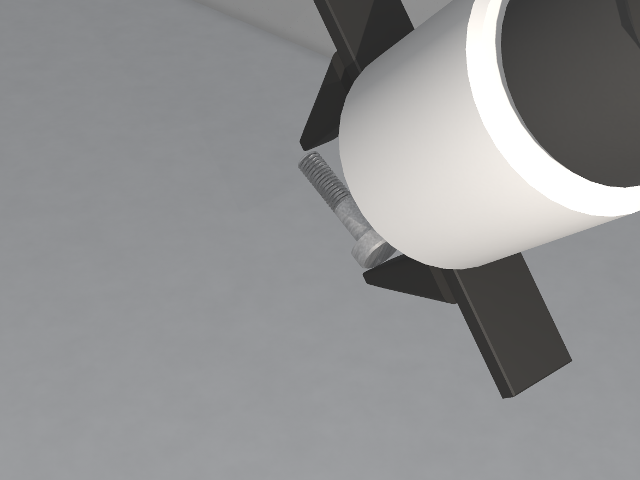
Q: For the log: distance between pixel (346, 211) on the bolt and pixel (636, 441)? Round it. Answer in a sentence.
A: The vector from pixel (346, 211) on the bolt to pixel (636, 441) has a length of 185 cm.
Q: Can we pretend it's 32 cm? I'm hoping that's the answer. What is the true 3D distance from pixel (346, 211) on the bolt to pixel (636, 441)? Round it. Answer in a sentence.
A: Measured in 3D, the distance from pixel (346, 211) on the bolt to pixel (636, 441) is 185 cm.
